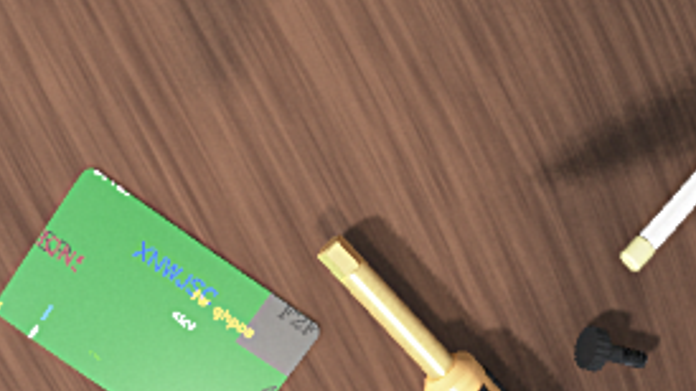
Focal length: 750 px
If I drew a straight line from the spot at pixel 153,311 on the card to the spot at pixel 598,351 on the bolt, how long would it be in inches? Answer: about 6 inches
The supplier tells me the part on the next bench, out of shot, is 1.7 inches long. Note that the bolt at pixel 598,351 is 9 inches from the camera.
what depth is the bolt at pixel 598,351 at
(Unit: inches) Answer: 9 inches
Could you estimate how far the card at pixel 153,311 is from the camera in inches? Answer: about 8 inches
